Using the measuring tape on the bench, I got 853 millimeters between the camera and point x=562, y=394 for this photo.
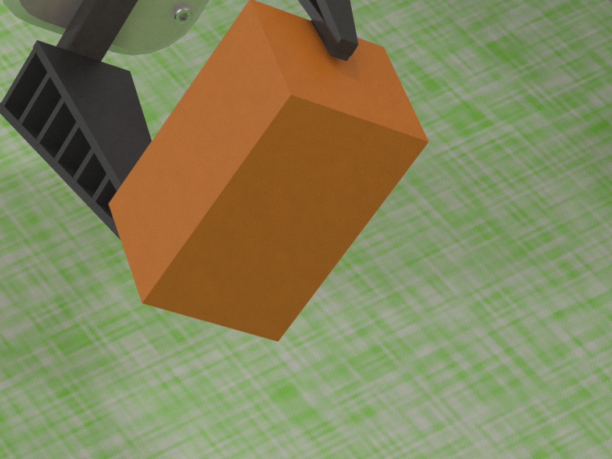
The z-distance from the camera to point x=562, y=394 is 853 millimeters.
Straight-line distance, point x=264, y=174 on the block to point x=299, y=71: 24 millimeters.
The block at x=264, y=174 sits 610 millimeters from the camera.
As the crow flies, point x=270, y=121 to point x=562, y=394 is 277 millimeters.
